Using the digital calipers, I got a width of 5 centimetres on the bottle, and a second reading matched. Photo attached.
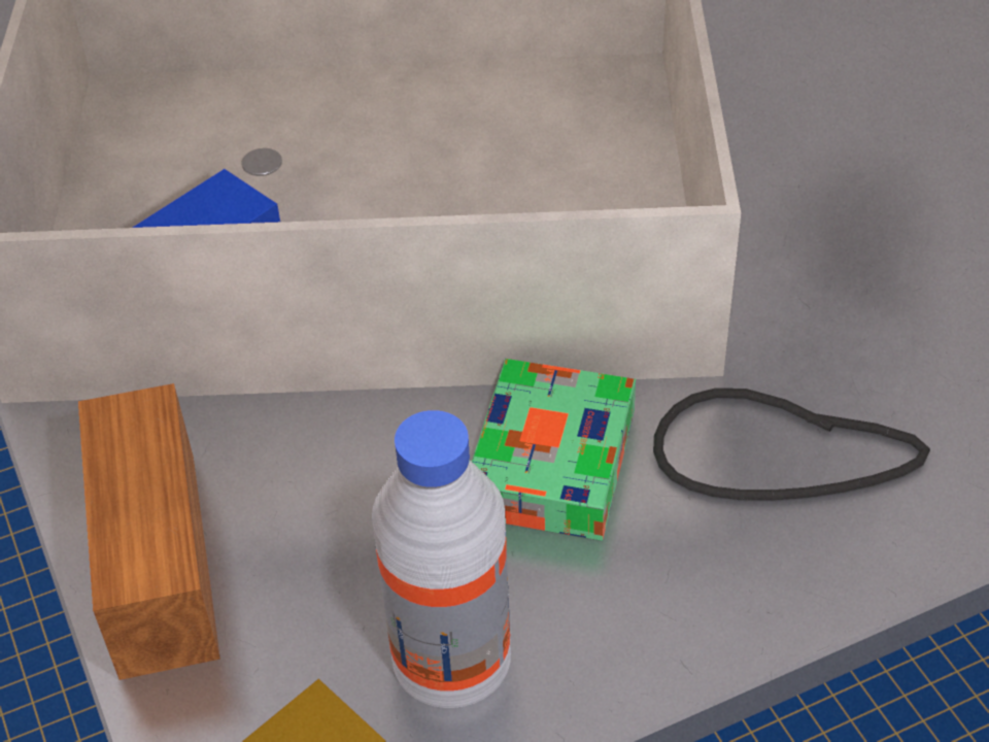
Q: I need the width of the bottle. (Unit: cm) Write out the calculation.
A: Actual size ≈ 5.0 cm (as stated)
Answer: 5.0 cm
